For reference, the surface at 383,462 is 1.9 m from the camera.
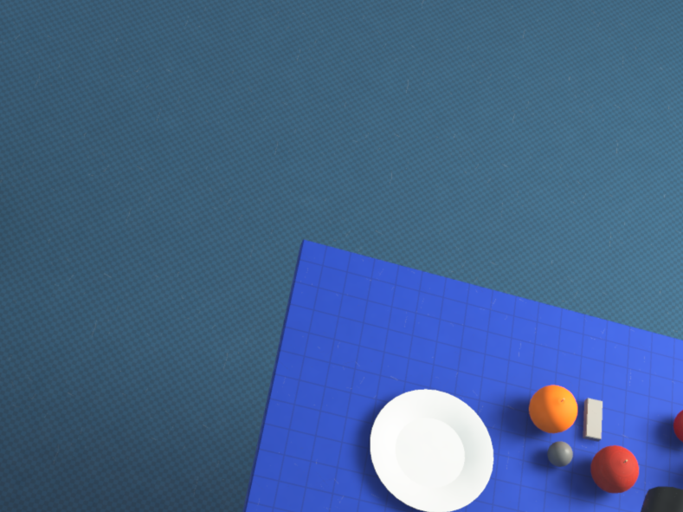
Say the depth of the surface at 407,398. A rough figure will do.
The camera is 2 m from the surface at 407,398.

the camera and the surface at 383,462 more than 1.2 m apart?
Yes.

